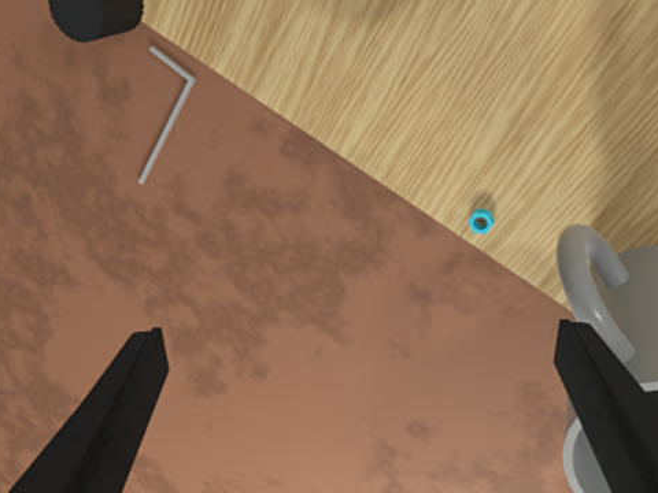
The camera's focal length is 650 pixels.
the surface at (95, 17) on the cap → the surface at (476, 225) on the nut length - 19 centimeters
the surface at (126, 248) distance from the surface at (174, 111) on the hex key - 9 centimeters
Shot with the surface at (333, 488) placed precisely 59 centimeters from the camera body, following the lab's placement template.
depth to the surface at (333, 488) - 59 centimeters
